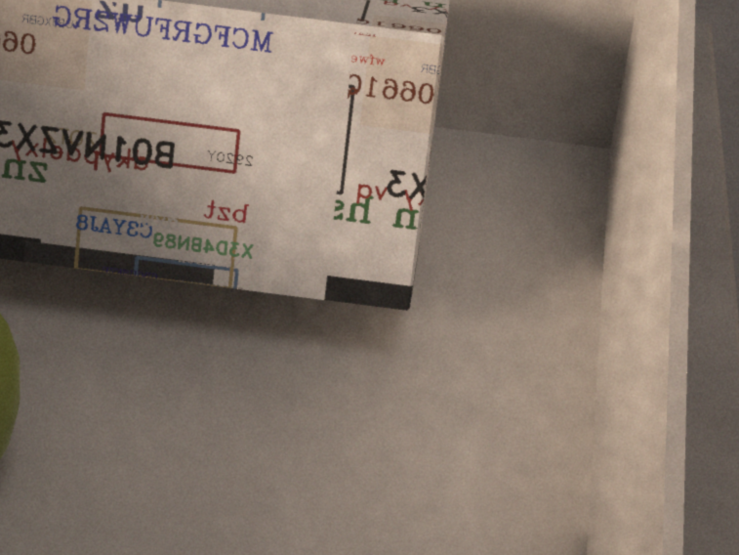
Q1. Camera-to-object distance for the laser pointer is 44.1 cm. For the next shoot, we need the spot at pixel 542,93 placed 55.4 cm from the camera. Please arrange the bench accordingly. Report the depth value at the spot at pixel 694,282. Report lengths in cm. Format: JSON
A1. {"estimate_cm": 85.6}

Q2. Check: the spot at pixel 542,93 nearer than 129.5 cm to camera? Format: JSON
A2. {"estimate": true}

